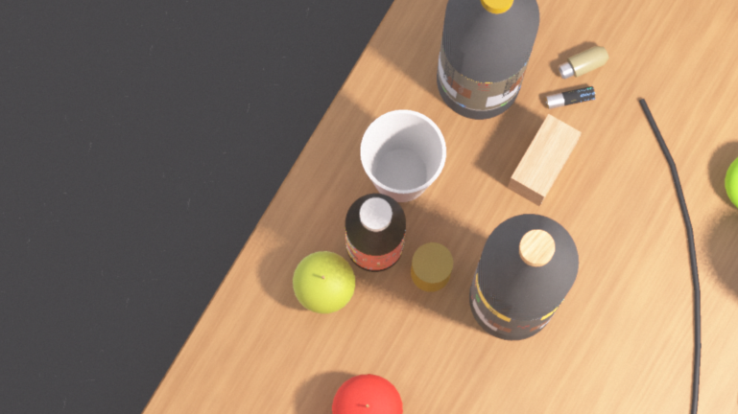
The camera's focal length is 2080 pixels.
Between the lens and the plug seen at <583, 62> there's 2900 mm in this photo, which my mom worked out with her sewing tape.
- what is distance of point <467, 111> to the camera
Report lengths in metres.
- 2.88 metres
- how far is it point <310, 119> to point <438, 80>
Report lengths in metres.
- 1.07 metres
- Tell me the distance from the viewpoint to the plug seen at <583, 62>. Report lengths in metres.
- 2.9 metres
